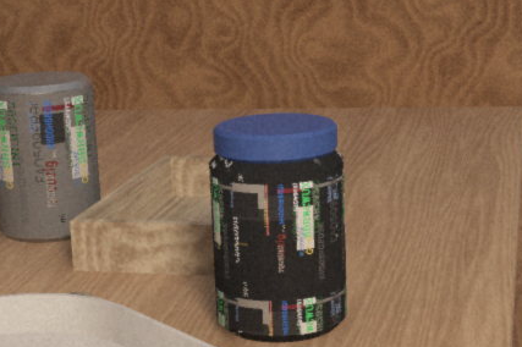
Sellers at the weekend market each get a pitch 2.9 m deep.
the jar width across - 0.07 m
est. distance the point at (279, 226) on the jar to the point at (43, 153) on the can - 0.28 m
